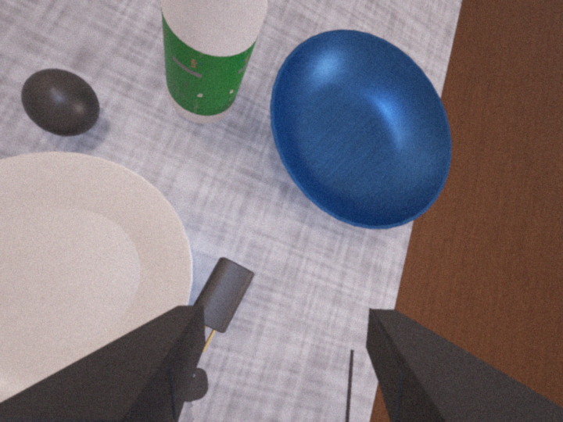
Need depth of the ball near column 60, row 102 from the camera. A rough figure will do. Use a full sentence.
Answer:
The range from the camera to the ball near column 60, row 102 is 7 in.
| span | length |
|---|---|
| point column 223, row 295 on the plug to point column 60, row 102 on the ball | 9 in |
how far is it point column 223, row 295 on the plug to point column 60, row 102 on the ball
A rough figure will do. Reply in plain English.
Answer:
Straight-line distance, point column 223, row 295 on the plug to point column 60, row 102 on the ball: 9 in.
